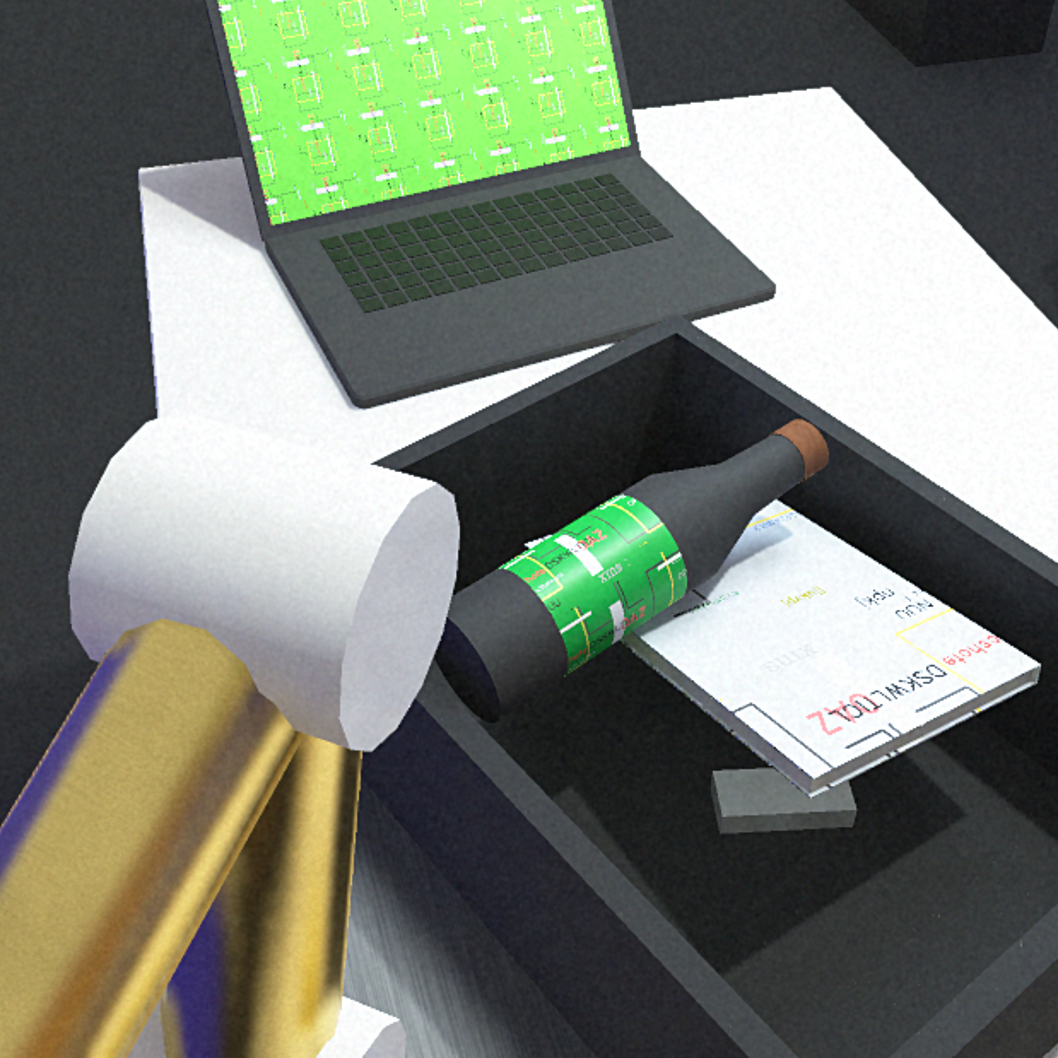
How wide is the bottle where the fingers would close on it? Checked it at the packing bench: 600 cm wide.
600 cm can't be right. It looks like about 5.7 cm.
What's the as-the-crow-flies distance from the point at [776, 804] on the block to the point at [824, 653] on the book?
8.9 cm.
